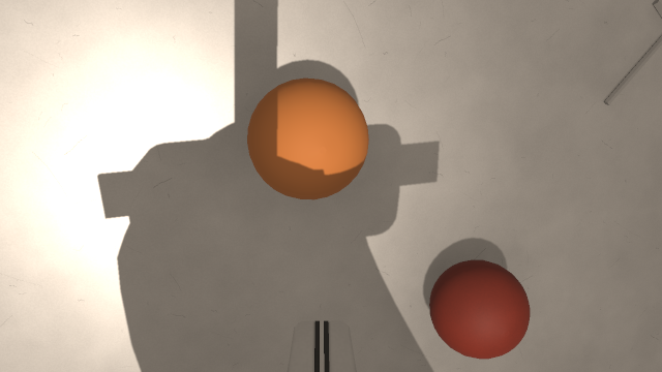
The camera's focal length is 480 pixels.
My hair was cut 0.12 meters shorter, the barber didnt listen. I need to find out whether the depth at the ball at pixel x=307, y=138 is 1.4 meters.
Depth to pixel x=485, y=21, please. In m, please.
approx. 0.27 meters
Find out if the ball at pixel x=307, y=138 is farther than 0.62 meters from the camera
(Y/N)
N
